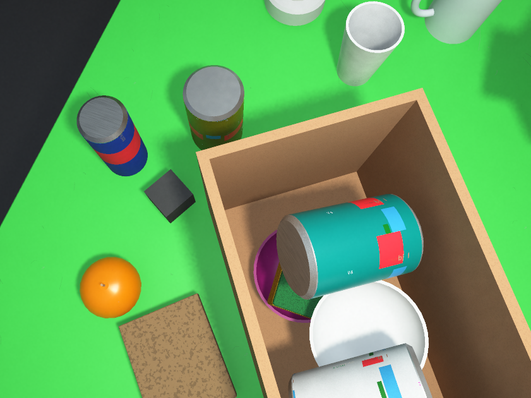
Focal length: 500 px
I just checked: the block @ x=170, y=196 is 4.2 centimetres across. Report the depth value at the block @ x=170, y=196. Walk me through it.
Actual size = 4.2 cm (your figure)
Edges: (156, 207), (184, 184)
Size in pixels = √((184 - 156)² + (207 - 184)²) = 36 px
Depth = focal length · actual size / size in pixels = 500 · 4.2 / 36 = 58.3 cm
